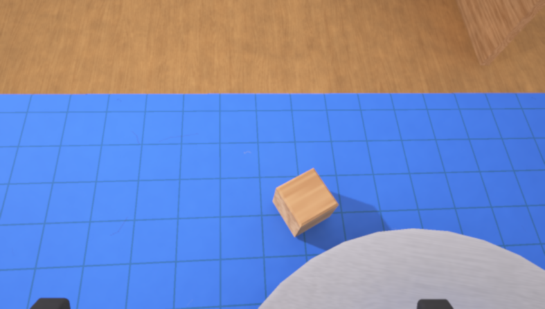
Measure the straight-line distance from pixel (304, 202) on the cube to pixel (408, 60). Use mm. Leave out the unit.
1438
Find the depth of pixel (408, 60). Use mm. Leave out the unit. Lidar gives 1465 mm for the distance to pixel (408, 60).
1465
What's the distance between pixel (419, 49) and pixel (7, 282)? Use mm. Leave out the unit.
1576
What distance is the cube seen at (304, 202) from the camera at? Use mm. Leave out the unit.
182
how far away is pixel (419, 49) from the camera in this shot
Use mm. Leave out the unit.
1495
